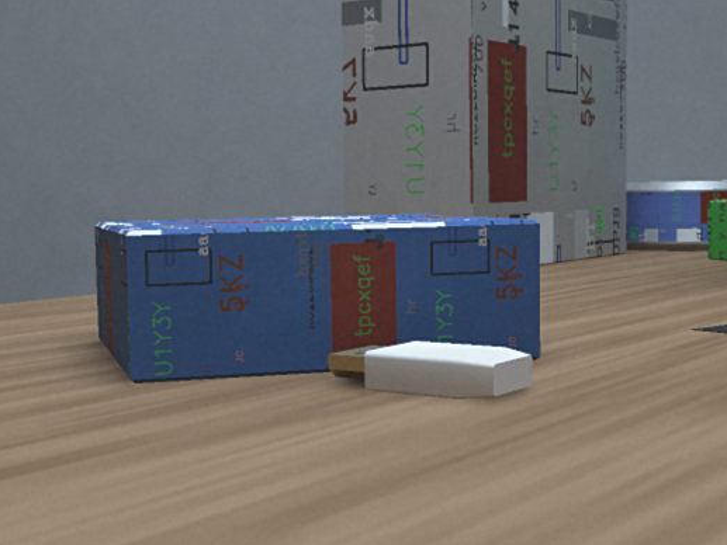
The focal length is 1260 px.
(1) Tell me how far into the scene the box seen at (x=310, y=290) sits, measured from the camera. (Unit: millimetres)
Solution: 242 mm
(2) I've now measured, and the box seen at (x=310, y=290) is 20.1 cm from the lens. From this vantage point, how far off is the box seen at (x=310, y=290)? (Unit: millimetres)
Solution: 201 mm
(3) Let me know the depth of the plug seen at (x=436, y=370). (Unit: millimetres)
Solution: 177 mm
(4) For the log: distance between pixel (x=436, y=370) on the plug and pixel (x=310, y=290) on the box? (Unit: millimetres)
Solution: 32 mm
